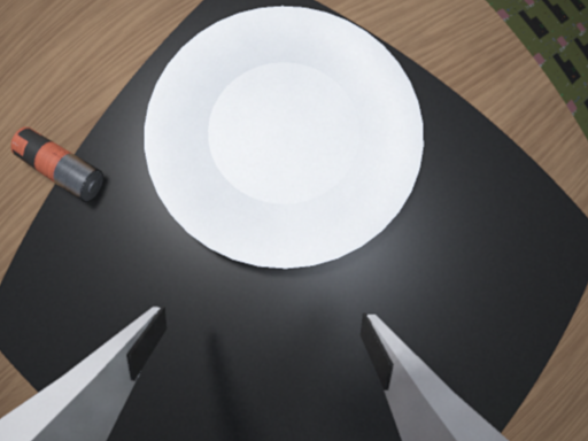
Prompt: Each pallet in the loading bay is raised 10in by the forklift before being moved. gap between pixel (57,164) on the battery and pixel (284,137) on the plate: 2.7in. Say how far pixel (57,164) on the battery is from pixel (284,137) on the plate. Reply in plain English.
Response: A string stretched from pixel (57,164) on the battery to pixel (284,137) on the plate would measure 2.7in.

